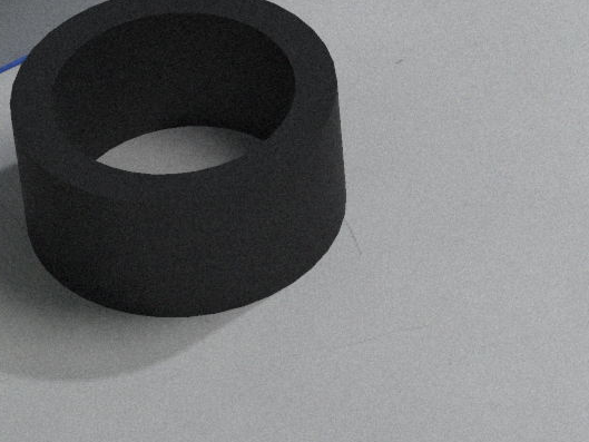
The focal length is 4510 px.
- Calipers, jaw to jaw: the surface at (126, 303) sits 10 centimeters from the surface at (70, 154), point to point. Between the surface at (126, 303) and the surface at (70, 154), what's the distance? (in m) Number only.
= 0.1
